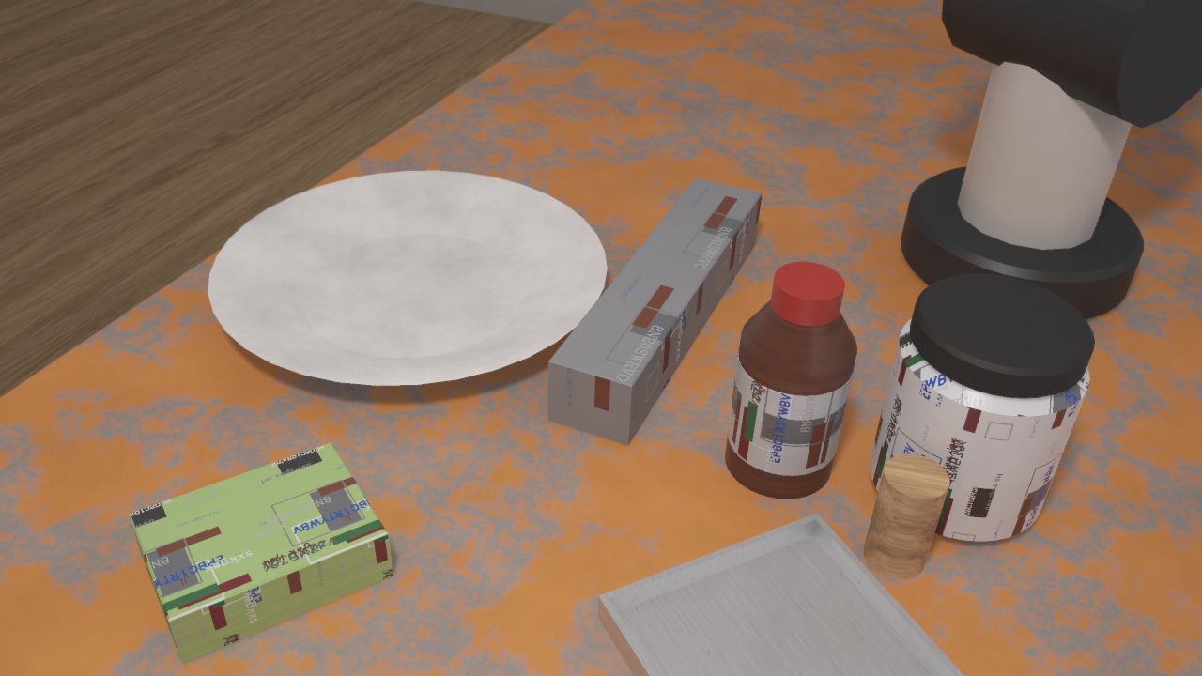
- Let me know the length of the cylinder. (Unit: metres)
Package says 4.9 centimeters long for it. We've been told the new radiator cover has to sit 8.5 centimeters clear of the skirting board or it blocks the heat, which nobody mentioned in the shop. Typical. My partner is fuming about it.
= 0.049
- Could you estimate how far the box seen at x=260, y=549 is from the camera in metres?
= 0.39
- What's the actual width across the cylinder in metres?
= 0.023
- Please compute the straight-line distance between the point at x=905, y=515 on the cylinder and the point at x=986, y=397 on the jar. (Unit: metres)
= 0.052
